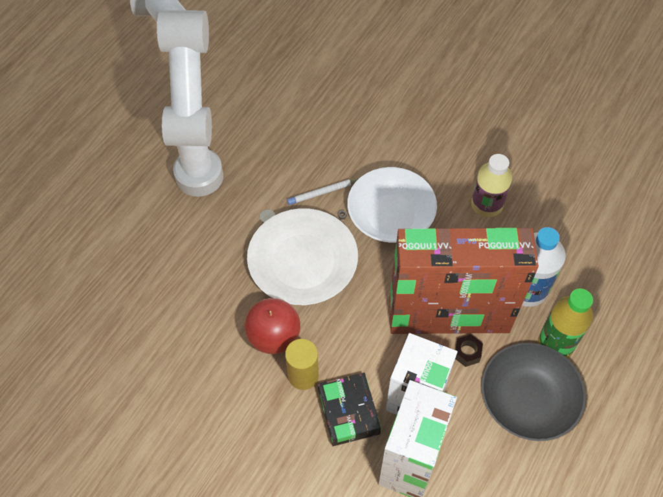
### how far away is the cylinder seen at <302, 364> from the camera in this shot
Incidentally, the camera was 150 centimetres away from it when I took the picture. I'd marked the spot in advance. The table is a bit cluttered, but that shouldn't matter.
150 centimetres

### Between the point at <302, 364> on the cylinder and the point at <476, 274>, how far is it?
about 34.4 centimetres

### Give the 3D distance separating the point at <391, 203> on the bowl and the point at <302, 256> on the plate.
about 22.6 centimetres

